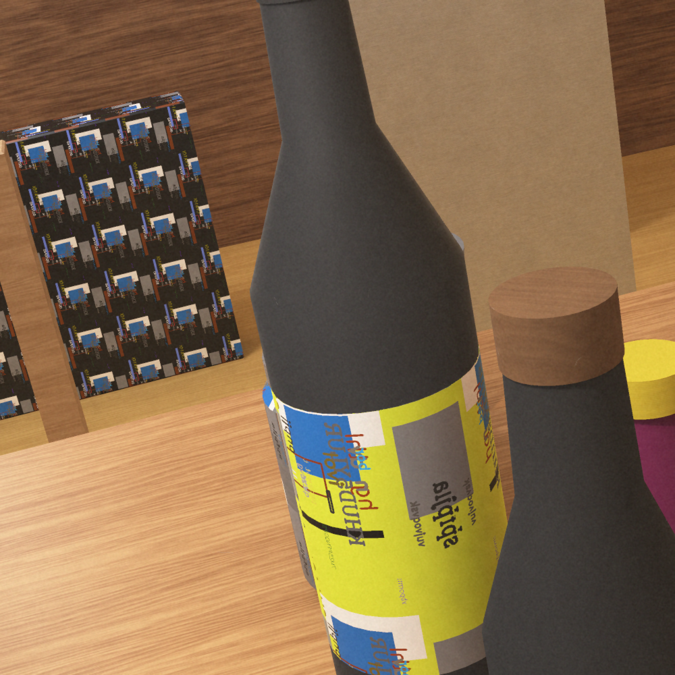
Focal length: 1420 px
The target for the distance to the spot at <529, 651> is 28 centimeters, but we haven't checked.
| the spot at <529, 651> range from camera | 34.8 centimeters |
